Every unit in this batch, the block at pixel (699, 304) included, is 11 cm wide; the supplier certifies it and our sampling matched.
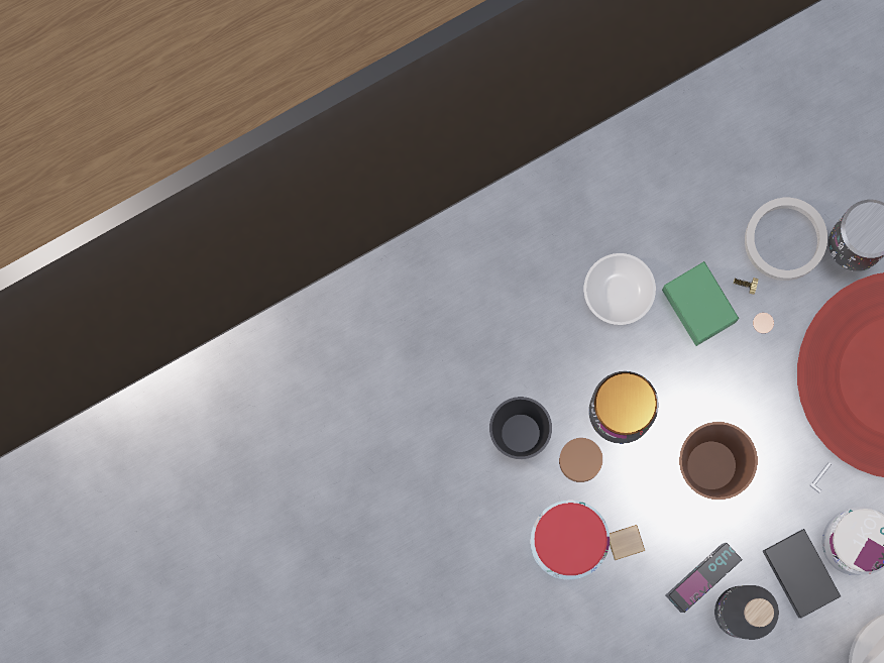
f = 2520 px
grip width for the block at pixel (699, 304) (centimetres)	11
